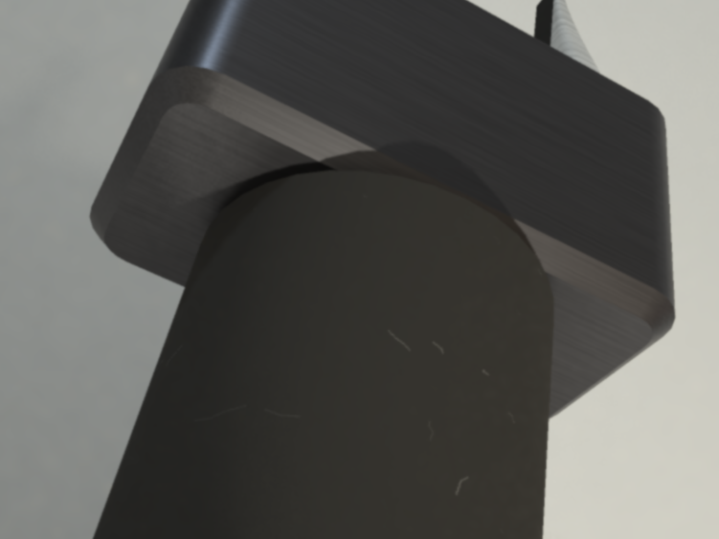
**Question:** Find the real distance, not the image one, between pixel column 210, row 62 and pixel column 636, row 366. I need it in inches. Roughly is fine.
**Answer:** 9 inches

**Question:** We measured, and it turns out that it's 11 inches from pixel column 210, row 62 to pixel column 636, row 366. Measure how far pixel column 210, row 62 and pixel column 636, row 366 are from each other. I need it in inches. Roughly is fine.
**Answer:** 11 inches

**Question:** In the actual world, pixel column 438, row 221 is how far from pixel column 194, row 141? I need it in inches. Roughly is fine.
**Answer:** 2 inches

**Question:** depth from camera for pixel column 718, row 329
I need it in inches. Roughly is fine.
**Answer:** 17 inches

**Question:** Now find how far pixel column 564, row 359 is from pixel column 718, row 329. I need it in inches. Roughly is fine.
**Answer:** 9 inches

